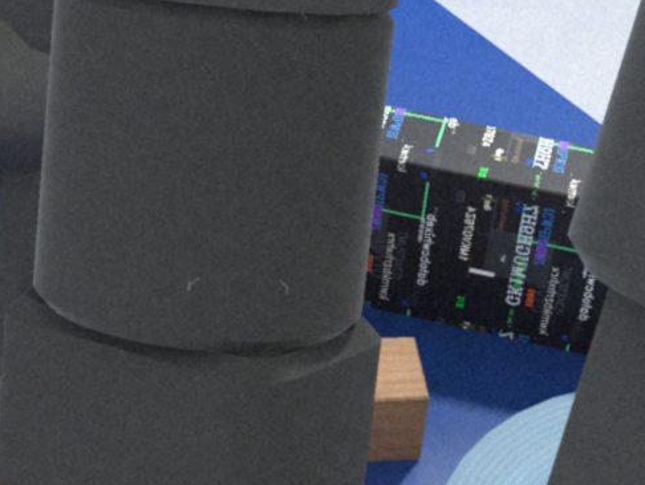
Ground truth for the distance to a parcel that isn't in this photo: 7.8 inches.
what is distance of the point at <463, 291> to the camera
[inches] 35.6 inches
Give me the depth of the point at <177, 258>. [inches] 14.5 inches
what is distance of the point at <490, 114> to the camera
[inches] 41.7 inches
